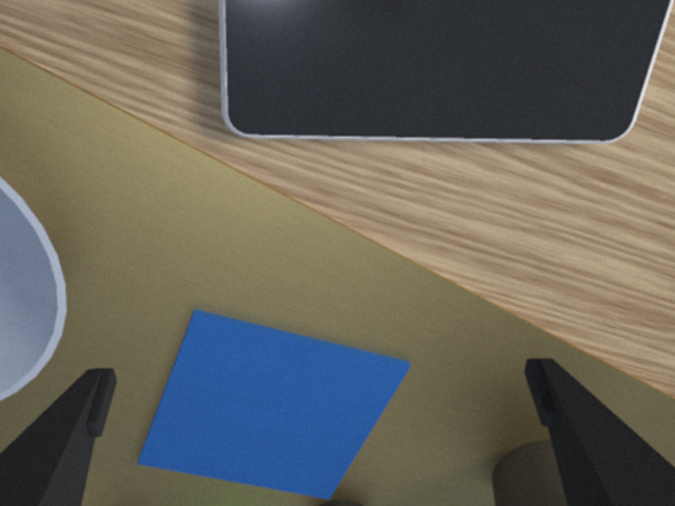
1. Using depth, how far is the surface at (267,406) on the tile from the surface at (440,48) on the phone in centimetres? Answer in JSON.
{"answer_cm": 17.6}
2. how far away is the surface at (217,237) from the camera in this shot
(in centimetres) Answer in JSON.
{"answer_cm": 27.8}
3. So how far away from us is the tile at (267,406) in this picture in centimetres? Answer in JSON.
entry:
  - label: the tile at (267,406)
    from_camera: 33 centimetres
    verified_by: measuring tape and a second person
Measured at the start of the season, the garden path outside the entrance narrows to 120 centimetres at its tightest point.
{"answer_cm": 33}
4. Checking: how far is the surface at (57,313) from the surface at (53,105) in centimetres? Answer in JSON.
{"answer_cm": 7.4}
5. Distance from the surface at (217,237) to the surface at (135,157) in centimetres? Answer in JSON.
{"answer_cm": 4.4}
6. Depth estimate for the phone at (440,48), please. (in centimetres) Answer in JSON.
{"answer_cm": 23.5}
